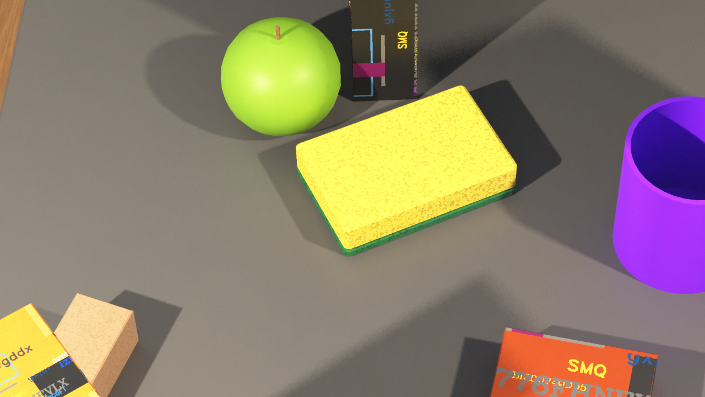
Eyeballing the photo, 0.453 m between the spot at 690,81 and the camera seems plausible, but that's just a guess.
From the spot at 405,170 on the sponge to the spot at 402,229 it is 0.034 m.
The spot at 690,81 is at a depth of 1.243 m.
